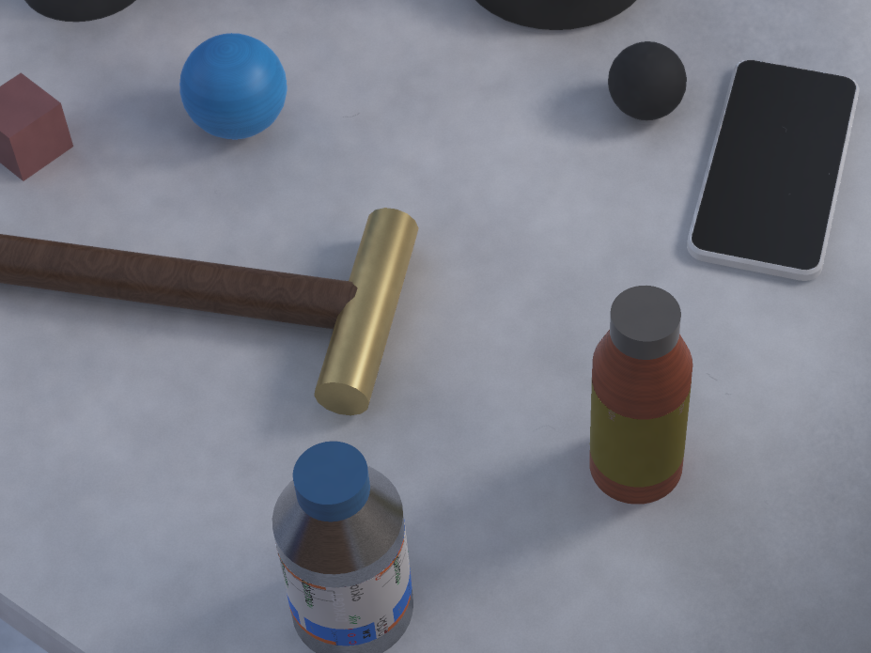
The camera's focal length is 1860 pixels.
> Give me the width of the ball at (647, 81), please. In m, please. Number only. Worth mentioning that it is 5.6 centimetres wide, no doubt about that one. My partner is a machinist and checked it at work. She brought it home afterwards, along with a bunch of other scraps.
0.056
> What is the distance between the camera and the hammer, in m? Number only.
1.222
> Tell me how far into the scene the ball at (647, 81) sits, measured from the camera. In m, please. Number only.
1.323
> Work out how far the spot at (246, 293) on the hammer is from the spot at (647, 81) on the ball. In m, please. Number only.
0.323
